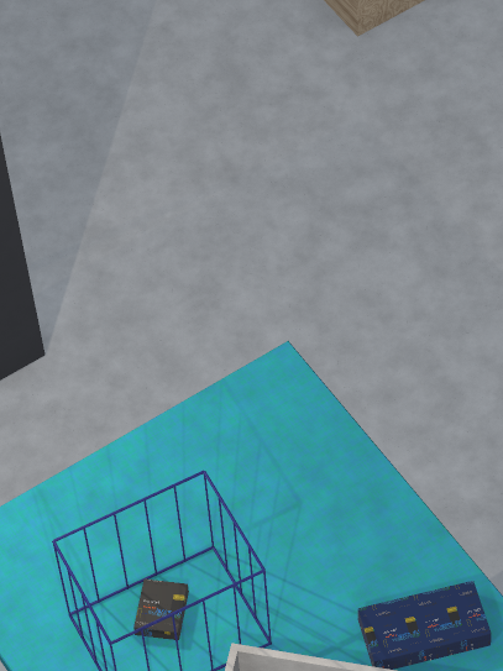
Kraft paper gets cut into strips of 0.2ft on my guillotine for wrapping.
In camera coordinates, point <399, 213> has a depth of 16.6ft.
